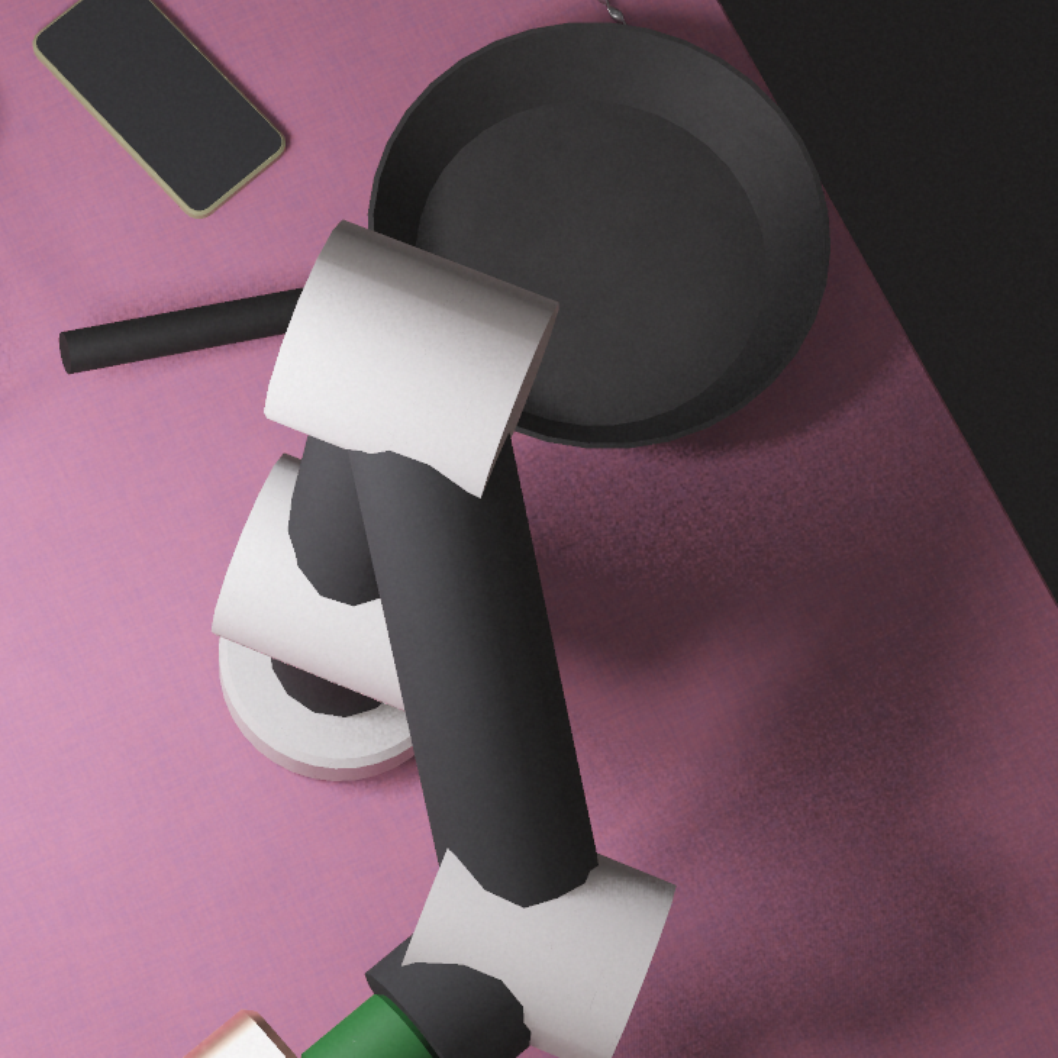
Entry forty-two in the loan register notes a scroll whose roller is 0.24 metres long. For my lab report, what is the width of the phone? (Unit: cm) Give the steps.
Distance from the camera ≈ 180.1 cm
Opposite edges: (115, 137), (204, 52)
Size in pixels = √((204 − 115)² + (137 − 52)²) = 123 px
Focal length ≈ 3340 px
True size = distance from the camera × size in pixels / focal length = 180.1 × 123 / 3340 = 6.6 cm
